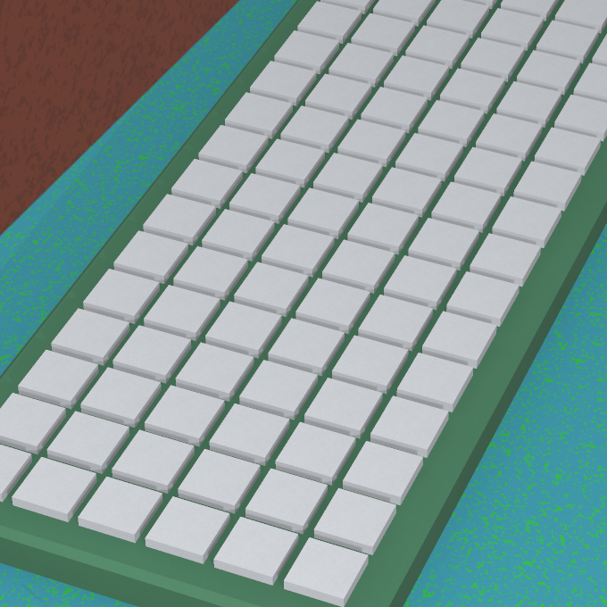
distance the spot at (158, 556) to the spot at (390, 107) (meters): 0.199
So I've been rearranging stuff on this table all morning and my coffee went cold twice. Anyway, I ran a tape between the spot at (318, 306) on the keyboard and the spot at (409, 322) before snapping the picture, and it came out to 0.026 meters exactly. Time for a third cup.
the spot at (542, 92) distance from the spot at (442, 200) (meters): 0.064
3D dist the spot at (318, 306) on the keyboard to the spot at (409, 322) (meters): 0.026
